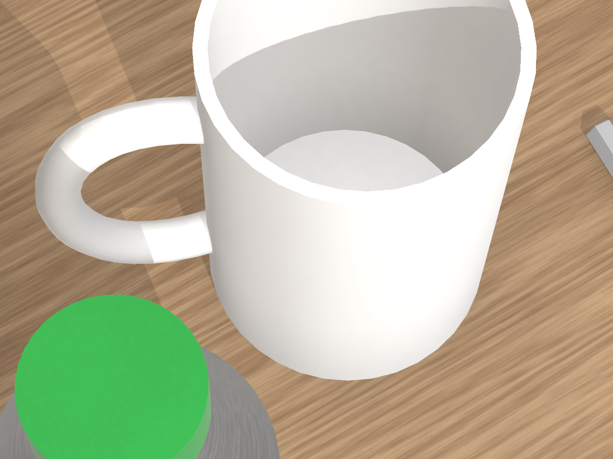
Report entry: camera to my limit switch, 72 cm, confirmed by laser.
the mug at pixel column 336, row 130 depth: 50 cm
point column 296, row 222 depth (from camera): 39.4 cm
